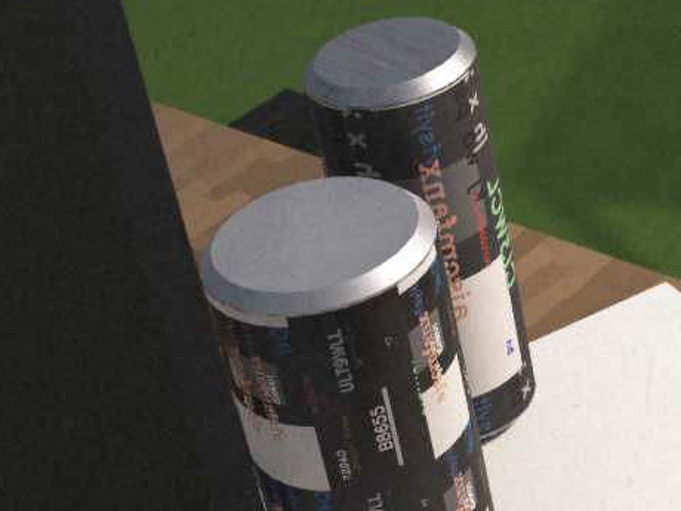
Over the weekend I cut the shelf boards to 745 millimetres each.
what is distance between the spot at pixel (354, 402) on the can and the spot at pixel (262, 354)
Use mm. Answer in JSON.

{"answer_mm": 28}

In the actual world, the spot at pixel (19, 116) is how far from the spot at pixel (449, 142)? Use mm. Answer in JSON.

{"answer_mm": 333}

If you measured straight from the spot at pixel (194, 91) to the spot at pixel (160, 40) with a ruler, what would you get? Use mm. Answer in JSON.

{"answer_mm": 191}

